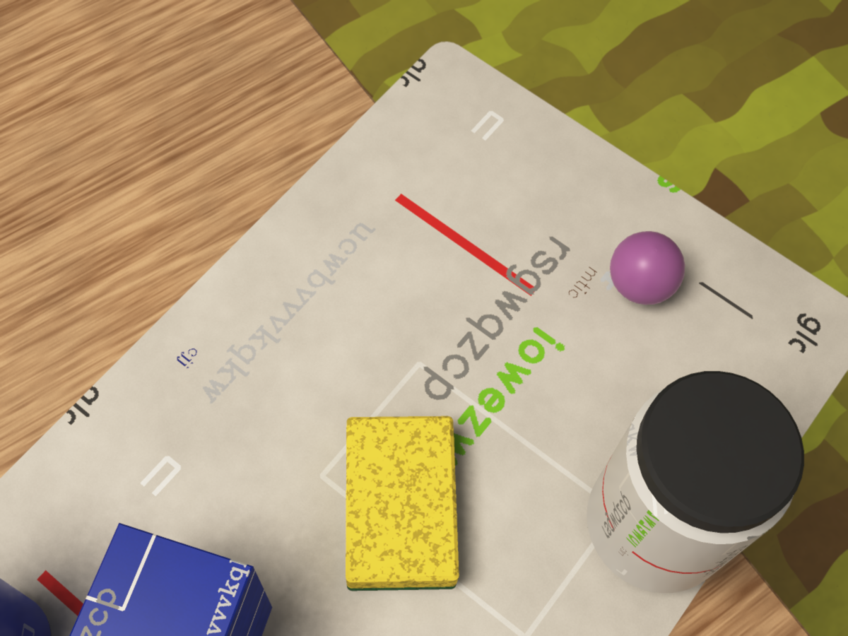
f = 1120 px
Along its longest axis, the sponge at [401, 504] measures 9.1 centimetres.
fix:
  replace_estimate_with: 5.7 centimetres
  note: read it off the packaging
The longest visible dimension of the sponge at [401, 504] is 5.7 centimetres.
